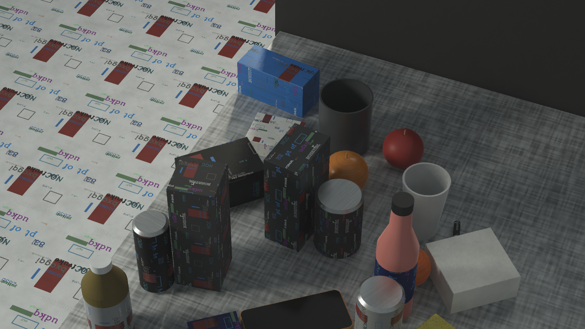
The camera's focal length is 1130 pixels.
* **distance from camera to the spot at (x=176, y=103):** 3.34 m
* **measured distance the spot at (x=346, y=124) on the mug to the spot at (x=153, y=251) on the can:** 0.41 m
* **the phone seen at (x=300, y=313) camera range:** 1.66 m
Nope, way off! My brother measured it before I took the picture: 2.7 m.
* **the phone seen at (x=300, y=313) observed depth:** 2.7 m
